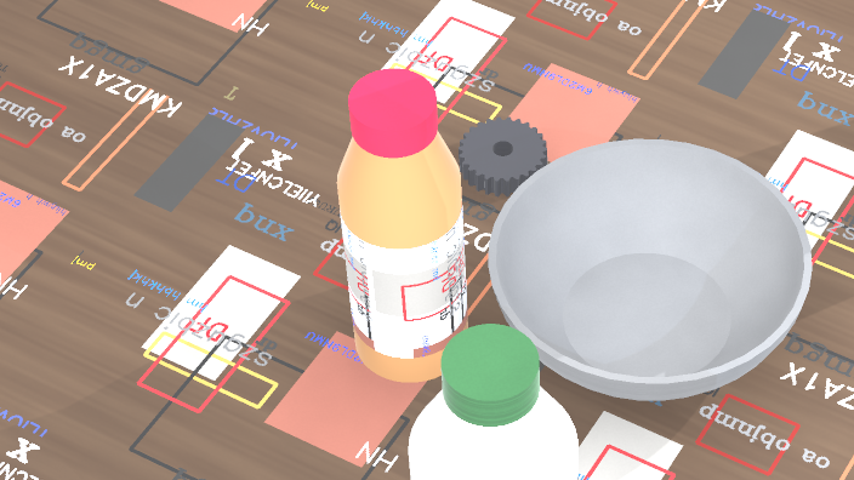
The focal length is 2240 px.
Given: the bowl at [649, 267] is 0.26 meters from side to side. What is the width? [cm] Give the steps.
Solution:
Physical size ≈ 26.0 cm (given)
So the width is 26.0 cm.
